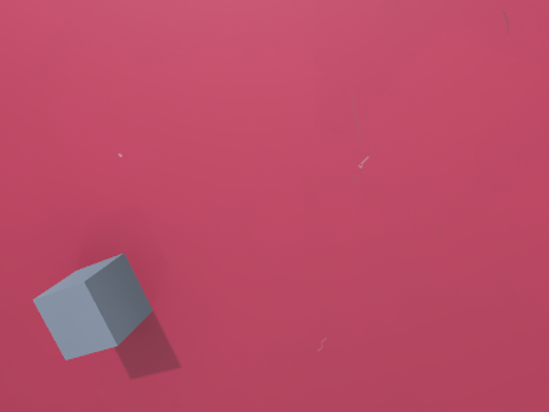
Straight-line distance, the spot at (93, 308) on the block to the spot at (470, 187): 13.3 centimeters.
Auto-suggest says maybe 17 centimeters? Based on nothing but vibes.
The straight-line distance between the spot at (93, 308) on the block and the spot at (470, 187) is 13.3 centimeters.
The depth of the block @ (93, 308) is 17.9 centimeters.
